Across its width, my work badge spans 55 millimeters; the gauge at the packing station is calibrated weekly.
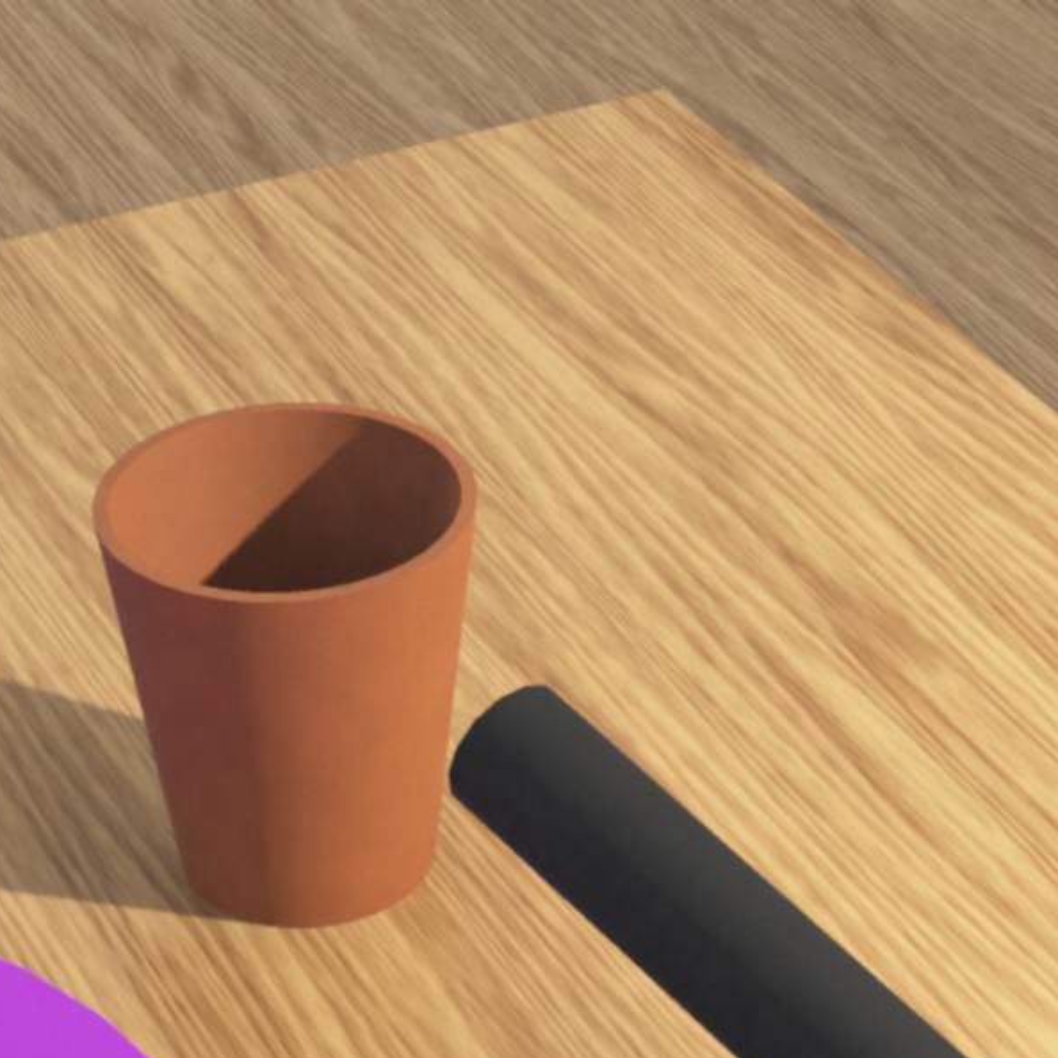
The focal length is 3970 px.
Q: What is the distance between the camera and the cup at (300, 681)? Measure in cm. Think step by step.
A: Actual size ≈ 6.1 cm
Opposite edges: (130, 665), (456, 665)
Size in the image = 456 - 130 = 326 px
Distance from the camera = focal length × actual size / size in the image = 3970 × 6.1 / 326 = 74.3 cm
